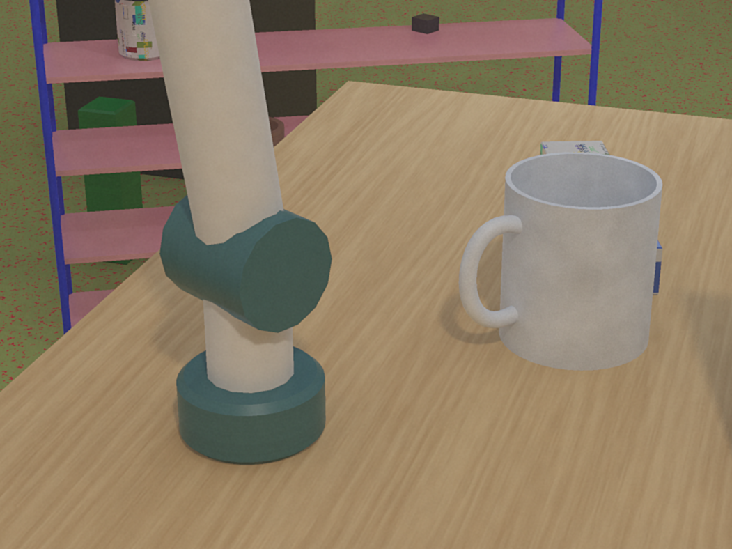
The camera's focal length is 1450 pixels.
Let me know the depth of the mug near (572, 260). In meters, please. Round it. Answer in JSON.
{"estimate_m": 0.79}
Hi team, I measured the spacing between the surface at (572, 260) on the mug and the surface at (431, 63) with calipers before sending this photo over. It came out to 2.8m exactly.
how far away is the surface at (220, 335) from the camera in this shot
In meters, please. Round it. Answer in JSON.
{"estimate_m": 0.72}
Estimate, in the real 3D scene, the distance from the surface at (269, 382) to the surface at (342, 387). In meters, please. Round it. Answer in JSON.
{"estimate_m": 0.08}
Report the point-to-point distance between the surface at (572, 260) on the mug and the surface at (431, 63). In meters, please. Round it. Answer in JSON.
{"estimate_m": 2.8}
